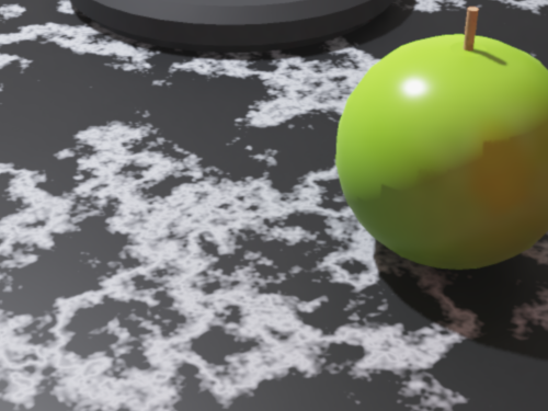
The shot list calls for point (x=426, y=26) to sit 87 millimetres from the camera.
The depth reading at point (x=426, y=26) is 407 millimetres.
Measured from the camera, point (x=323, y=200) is 299 millimetres away.
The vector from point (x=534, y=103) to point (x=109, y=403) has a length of 117 millimetres.
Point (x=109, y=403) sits 228 millimetres from the camera.
